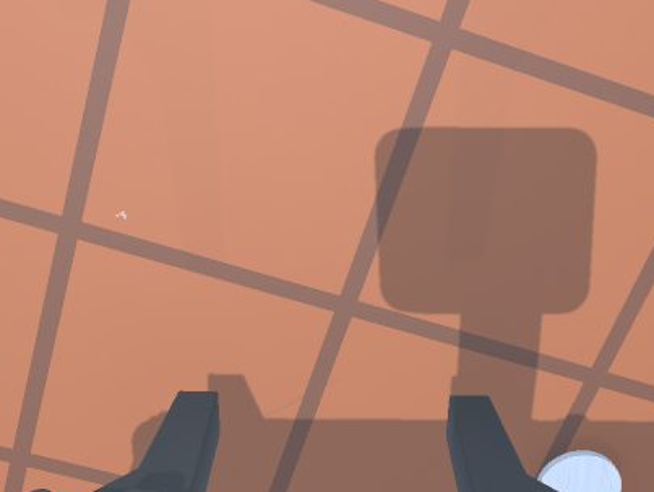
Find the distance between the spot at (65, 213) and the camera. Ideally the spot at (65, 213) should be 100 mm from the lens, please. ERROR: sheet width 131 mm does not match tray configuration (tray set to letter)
The camera is separated from the spot at (65, 213) by 132 mm.
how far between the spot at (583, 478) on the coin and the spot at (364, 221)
Between the spot at (583, 478) on the coin and the spot at (364, 221), the distance is 76 mm.
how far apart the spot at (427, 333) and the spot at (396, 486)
The 3D distance between the spot at (427, 333) and the spot at (396, 486) comes to 38 mm.
